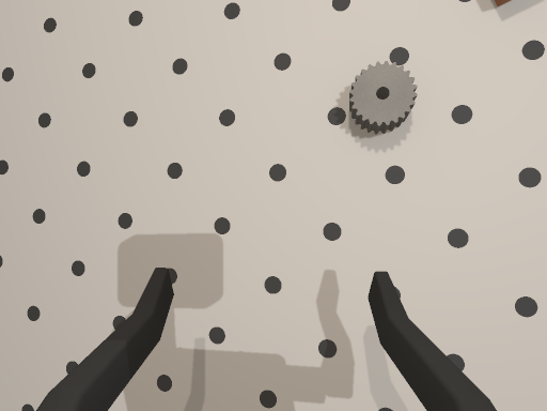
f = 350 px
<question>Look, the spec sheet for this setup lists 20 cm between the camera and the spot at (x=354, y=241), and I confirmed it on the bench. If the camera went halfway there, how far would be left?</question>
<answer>10 cm</answer>
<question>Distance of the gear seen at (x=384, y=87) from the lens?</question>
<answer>Roughly 18.1 cm</answer>
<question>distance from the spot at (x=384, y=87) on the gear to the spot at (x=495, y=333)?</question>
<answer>Roughly 14 cm</answer>
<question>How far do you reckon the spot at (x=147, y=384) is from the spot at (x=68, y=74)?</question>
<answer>Roughly 21.3 cm</answer>
